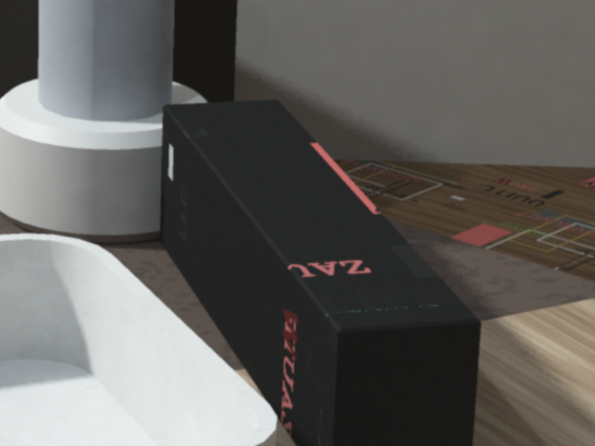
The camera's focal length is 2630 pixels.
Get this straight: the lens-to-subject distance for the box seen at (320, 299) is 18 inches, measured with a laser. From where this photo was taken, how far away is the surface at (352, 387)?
17.7 inches
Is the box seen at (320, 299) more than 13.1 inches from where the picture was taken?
yes
